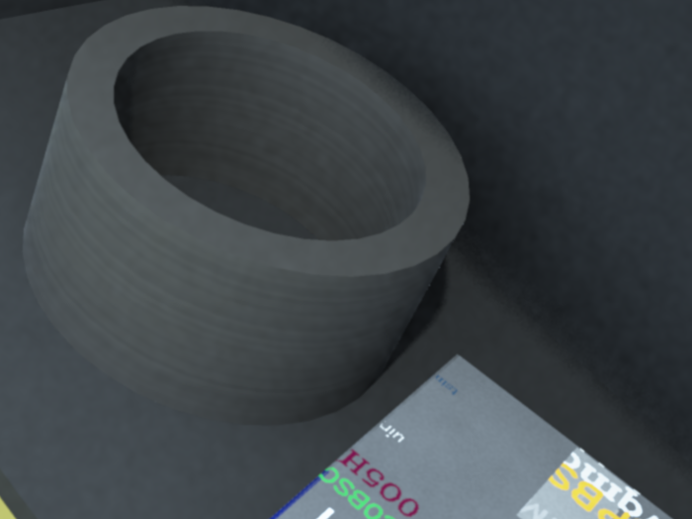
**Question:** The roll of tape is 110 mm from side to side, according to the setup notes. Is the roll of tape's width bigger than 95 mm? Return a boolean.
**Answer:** true

